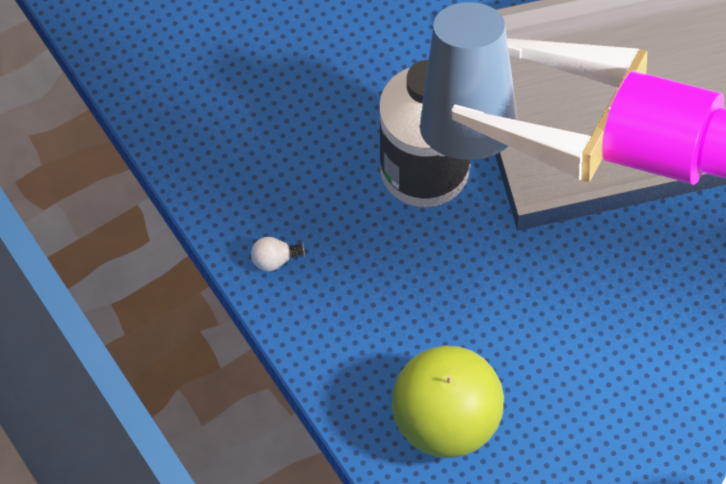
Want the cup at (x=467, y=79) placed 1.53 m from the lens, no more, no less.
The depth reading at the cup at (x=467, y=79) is 1.87 m.
